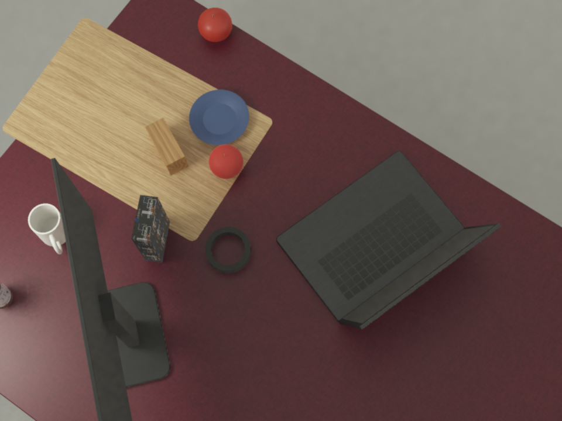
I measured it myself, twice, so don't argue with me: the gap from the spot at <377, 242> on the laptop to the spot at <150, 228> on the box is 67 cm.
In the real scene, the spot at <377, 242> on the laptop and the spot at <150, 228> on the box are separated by 67 cm, point to point.
